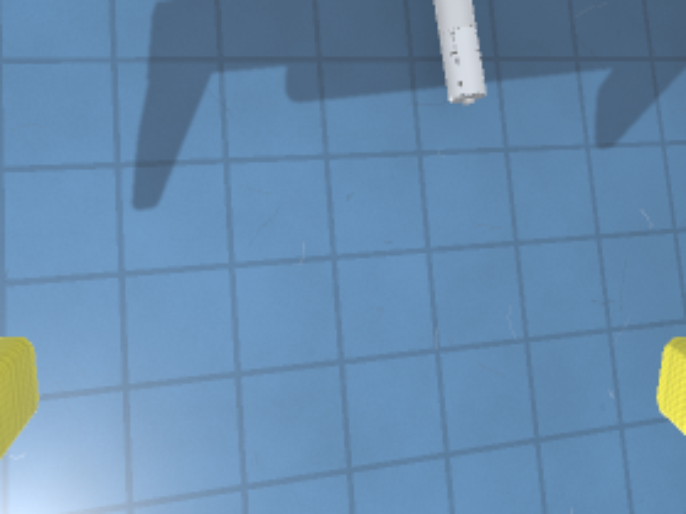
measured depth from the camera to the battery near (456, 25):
16 cm
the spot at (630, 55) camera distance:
19 cm
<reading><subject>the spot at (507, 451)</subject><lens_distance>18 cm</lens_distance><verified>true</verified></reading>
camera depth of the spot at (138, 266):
15 cm
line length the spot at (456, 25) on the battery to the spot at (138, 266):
11 cm
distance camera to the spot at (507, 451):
18 cm
